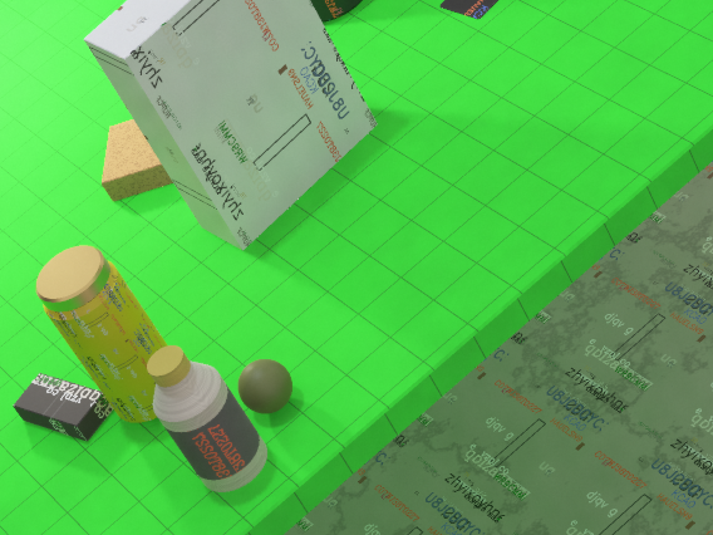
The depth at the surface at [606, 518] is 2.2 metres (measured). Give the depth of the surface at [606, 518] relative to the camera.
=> 2.2 metres
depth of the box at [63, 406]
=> 1.71 metres
